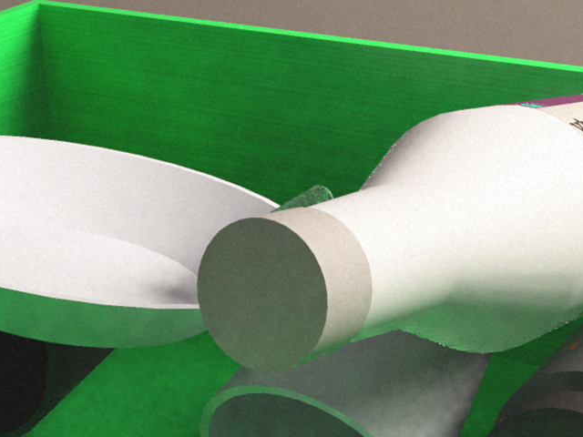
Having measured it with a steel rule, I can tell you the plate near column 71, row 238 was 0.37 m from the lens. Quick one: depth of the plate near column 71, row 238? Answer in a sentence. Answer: That's given as 0.37 m.
